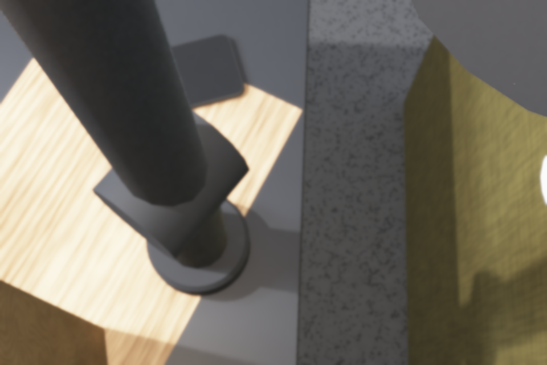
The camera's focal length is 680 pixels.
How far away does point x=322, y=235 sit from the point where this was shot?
1343 mm
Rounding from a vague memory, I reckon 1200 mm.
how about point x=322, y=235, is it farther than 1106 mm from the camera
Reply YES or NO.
YES
